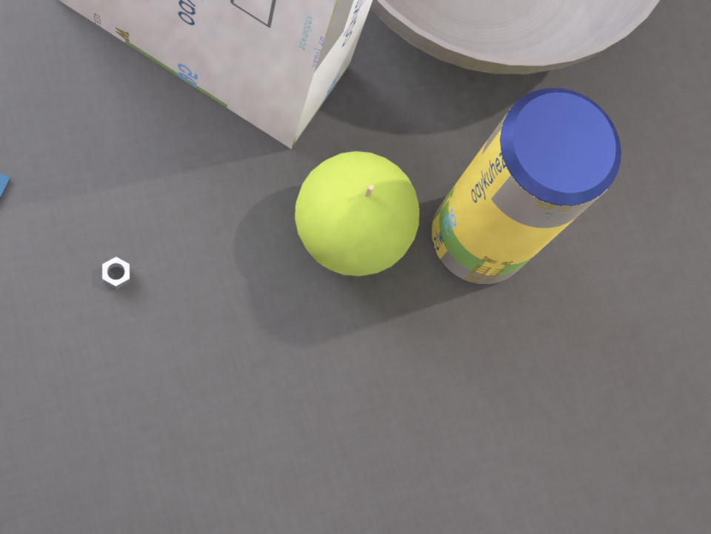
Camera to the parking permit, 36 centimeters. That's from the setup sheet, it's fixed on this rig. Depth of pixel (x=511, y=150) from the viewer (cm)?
47.1 centimeters
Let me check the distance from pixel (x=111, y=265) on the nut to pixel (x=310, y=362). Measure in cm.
10.9 centimeters
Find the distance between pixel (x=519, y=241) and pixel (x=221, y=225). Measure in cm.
15.6 centimeters
